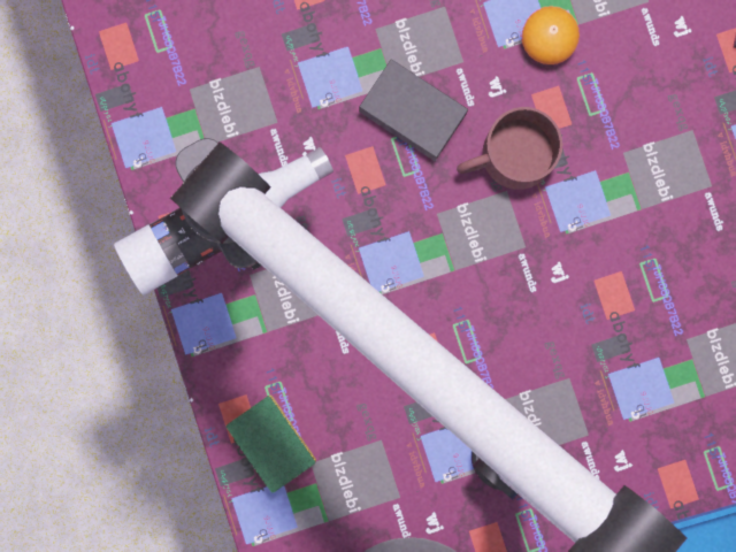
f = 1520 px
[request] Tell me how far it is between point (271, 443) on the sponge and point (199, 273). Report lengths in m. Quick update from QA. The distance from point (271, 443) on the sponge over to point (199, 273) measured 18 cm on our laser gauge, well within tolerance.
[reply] It comes to 0.18 m.
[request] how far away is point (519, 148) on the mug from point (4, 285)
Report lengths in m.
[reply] Straight line: 0.86 m.
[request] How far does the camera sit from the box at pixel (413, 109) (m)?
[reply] Depth: 1.44 m.
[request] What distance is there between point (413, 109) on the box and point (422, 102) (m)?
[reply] It comes to 0.01 m.
